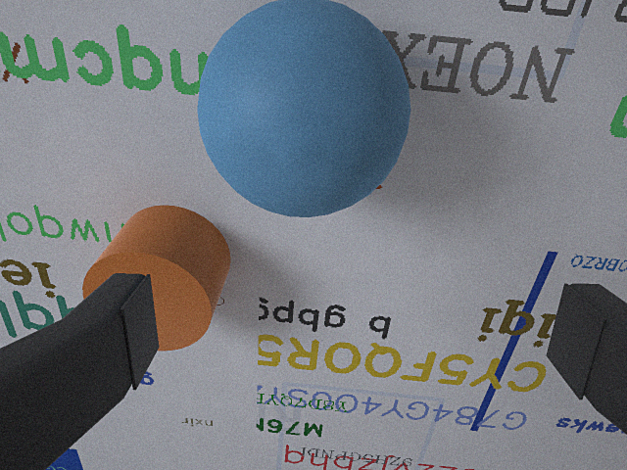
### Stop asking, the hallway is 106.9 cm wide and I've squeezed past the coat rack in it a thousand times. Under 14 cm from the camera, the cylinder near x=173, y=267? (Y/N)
N

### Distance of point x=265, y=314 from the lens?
23.9 cm

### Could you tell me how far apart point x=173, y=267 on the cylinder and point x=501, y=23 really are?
14.9 cm

